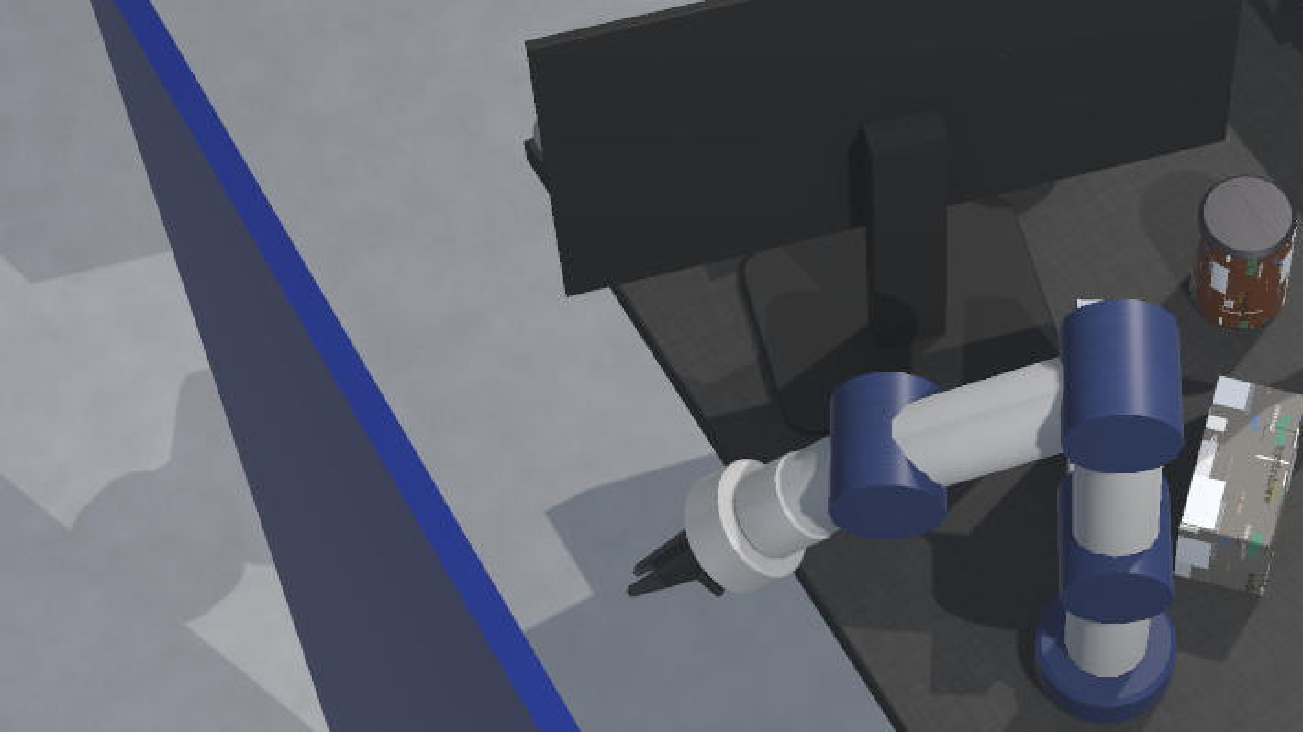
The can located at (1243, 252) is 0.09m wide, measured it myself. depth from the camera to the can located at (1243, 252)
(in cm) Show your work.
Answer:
Actual span = 9.0 cm (your figure)
Opposite edges: (1195, 245), (1291, 259)
Span in the image = √((1291 - 1195)² + (259 - 245)²) = 97 px
Focal length ≈ 3560 px
Depth = focal length × actual span / span in the image = 3560 × 9.0 / 97 = 330.3 cm
